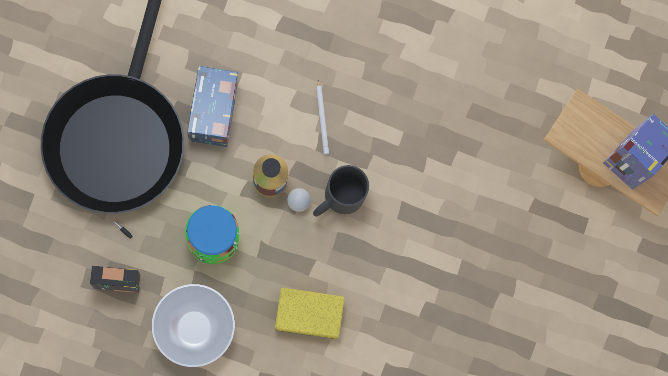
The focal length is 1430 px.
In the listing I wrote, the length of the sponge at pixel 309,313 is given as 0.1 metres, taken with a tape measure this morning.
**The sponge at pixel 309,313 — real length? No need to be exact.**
0.1 metres

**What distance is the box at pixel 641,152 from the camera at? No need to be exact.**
around 2.1 metres

